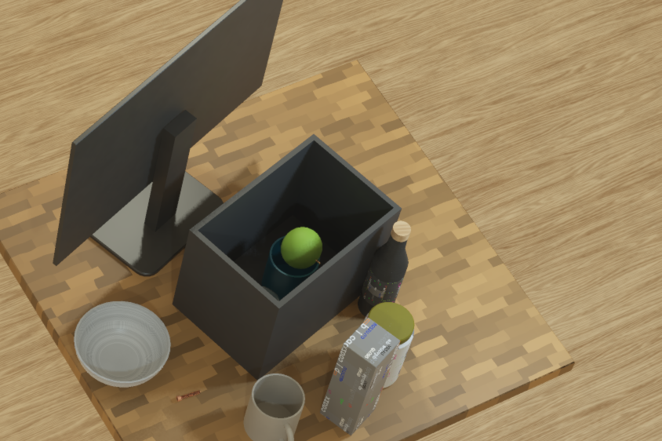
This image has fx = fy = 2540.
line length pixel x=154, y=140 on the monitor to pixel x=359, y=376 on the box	0.51 metres
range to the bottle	4.2 metres
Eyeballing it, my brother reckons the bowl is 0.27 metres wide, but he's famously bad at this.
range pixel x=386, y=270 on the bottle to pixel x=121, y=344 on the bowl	0.45 metres
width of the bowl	0.16 metres
